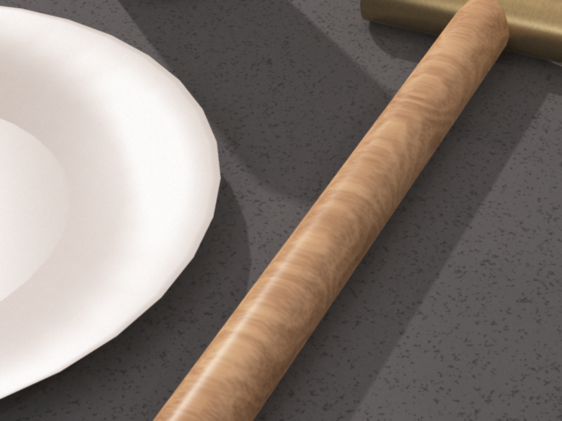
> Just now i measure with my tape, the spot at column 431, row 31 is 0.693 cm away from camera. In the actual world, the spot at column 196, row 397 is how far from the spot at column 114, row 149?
Just about 0.159 meters.
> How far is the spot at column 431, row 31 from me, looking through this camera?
I think there's been a mix-up: it looks like 0.693 meters, not 0.693 cm.
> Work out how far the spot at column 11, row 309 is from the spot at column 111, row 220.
Approximately 0.055 meters.
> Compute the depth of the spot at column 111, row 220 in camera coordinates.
Close to 0.583 meters.
